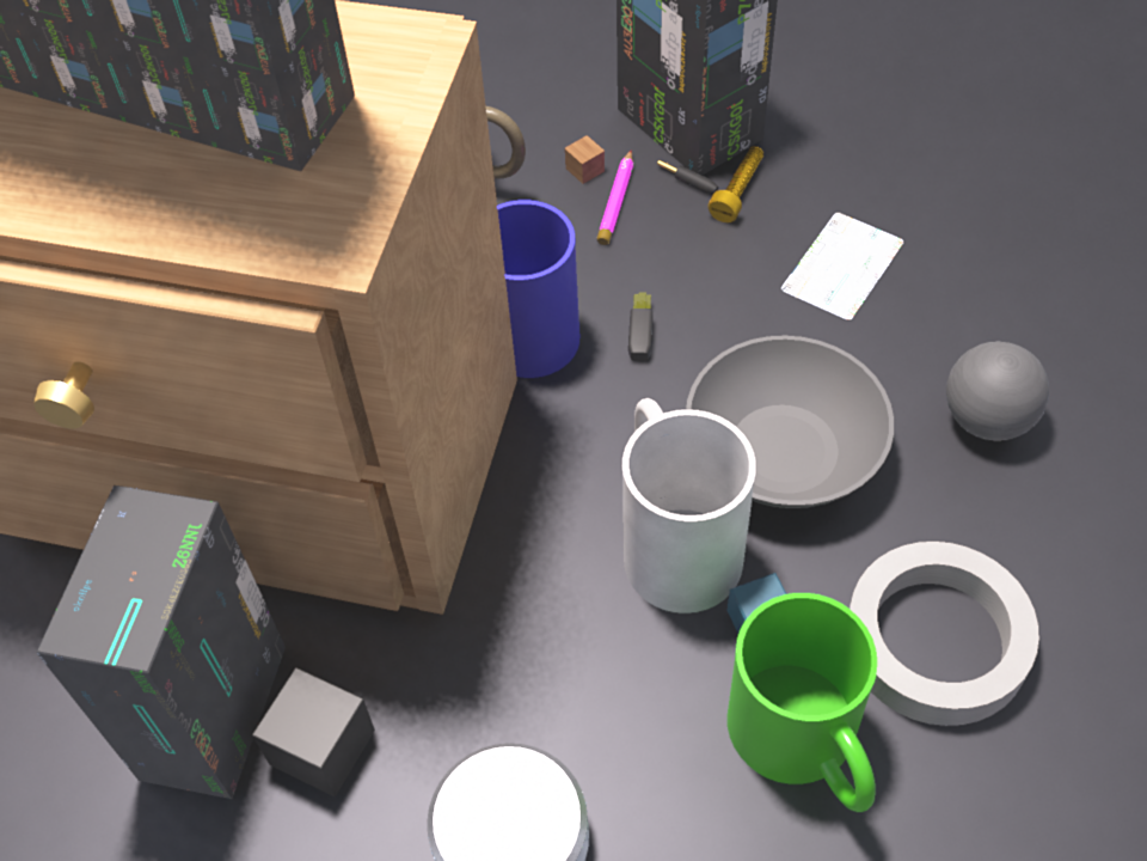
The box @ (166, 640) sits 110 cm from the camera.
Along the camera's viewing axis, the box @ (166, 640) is 110 cm out.
